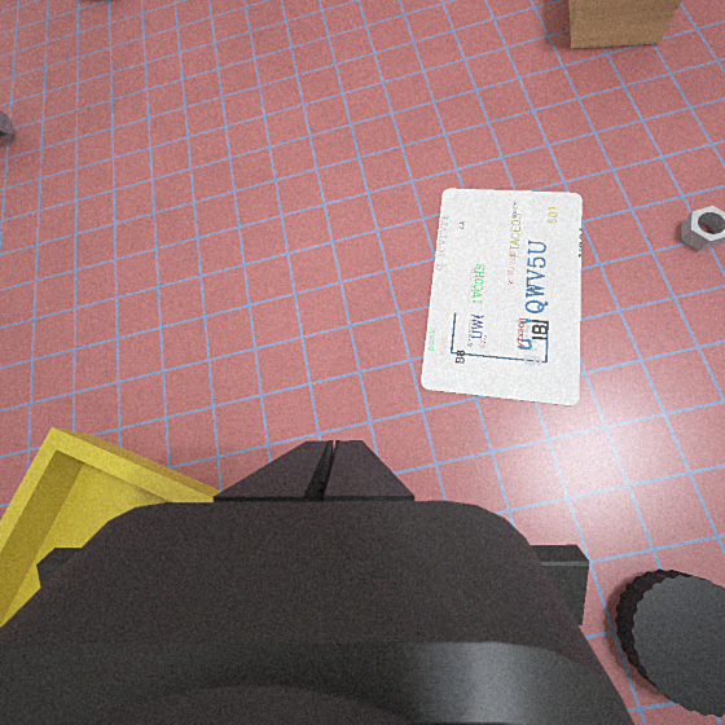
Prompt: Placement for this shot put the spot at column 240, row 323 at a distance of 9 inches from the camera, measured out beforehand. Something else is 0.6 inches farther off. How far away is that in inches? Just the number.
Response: 9.6

